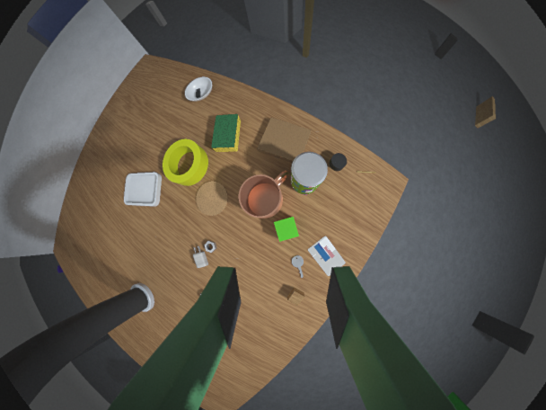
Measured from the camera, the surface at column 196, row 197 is 0.48 m away.
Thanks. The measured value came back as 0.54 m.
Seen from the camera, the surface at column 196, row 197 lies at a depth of 0.54 m.
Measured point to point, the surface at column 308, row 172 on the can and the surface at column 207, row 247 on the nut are 0.34 m apart.
